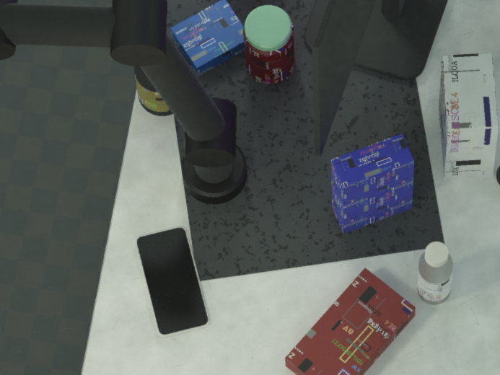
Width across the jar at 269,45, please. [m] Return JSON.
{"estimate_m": 0.07}
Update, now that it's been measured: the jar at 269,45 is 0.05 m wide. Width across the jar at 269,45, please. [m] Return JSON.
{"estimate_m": 0.05}
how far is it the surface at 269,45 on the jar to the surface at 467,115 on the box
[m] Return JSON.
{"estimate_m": 0.22}
